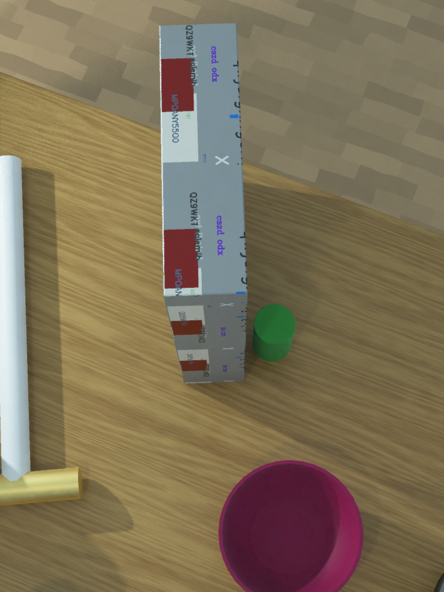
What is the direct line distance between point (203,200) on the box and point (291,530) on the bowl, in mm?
342 mm
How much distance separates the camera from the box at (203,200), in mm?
666 mm
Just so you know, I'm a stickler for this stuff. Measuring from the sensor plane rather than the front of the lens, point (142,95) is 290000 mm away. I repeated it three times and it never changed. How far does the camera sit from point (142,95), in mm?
290000 mm can't be right. It looks like about 1723 mm.
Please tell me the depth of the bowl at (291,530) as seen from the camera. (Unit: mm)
873 mm
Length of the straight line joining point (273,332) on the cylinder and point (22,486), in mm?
249 mm
